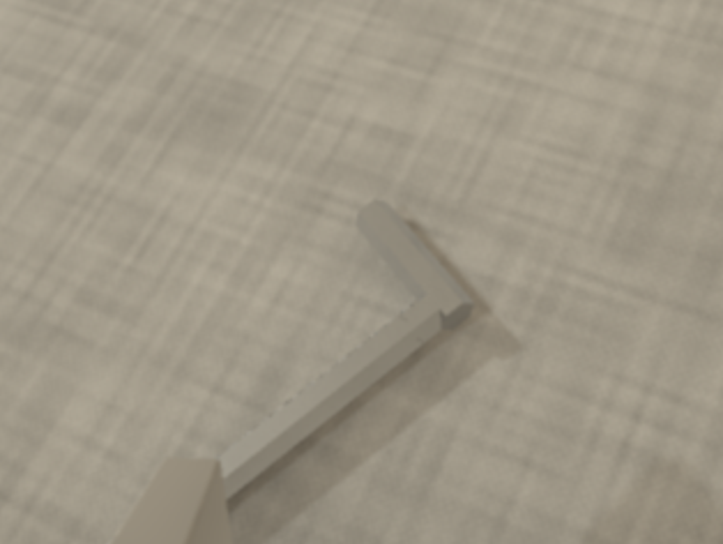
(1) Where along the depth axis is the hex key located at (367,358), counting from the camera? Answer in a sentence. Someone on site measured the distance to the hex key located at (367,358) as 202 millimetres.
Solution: The camera is 202 millimetres from the hex key located at (367,358).
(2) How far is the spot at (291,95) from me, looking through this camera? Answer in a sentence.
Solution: That's 246 millimetres.
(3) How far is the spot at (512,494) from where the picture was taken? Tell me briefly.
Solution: 190 millimetres from the camera.
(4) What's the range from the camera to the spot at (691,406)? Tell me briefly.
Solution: 186 millimetres.
